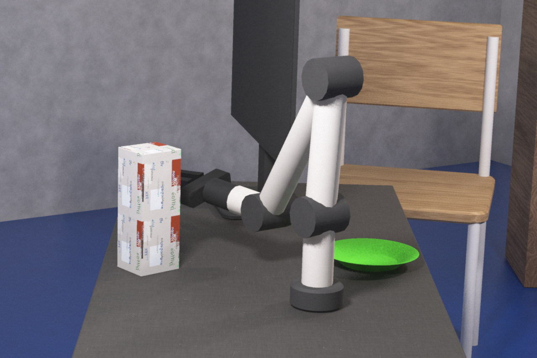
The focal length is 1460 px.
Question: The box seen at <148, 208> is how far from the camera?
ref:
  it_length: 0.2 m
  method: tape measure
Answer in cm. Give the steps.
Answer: Actual size = 20.0 cm (from the question)
Endpoints: (148, 275), (149, 142)
Size in the image = √((149 - 148)² + (275 - 142)²) = 133 px
Depth = focal length · actual size / size in the image = 1460 · 20.0 / 133 = 219.5 cm
